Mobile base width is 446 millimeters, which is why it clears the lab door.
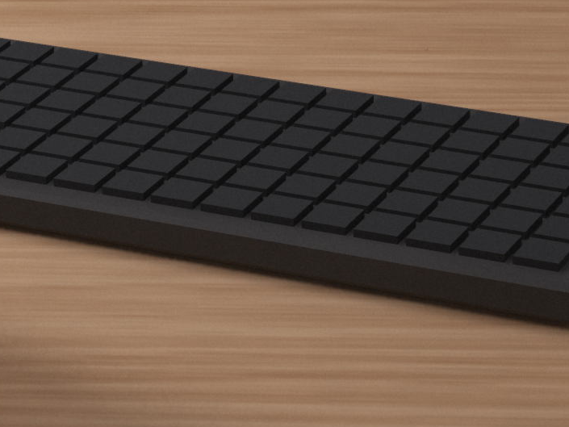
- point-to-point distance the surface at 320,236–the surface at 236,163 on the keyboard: 66 millimeters.
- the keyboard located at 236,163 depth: 1194 millimeters.
